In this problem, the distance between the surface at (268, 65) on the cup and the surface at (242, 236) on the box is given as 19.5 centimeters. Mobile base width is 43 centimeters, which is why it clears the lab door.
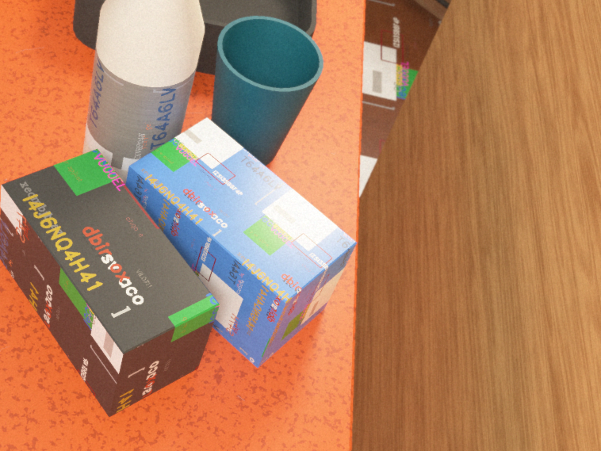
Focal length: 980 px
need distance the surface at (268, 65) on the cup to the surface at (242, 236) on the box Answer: 19.5 centimeters
